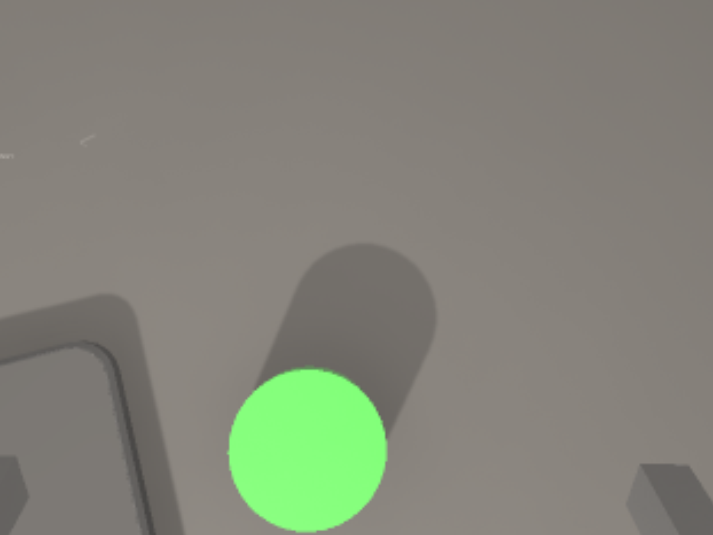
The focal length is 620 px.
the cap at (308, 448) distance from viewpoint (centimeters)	16
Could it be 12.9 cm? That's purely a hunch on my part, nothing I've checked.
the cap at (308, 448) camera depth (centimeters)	16
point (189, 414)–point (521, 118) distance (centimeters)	13.3
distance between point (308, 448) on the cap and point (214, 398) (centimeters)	3.5
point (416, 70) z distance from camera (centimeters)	19.3
